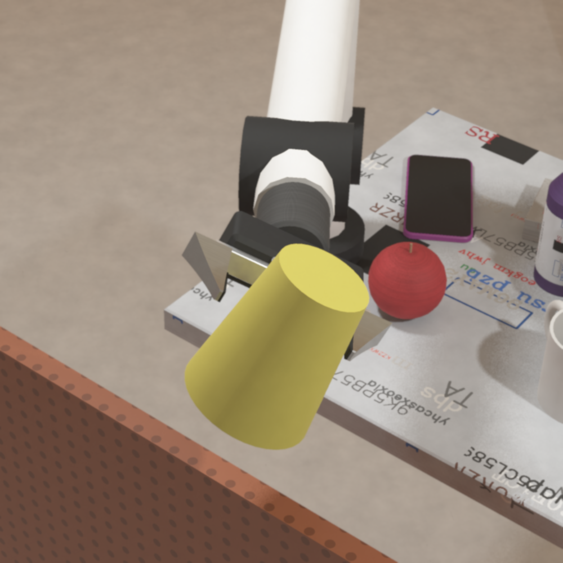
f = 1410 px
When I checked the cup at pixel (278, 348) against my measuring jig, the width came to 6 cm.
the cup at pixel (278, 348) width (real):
6 cm
